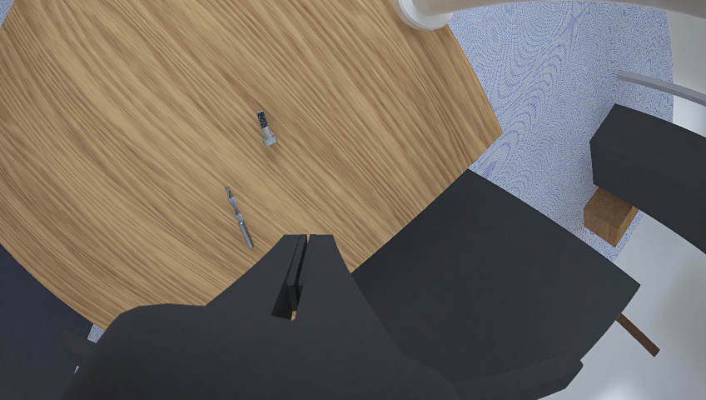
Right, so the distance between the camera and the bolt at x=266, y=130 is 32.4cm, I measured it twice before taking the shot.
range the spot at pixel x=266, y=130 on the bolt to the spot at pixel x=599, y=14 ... 228.3cm.
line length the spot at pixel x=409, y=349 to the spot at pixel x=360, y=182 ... 40cm.
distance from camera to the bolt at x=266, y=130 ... 32.4cm.
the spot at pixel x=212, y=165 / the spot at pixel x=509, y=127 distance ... 135.4cm.
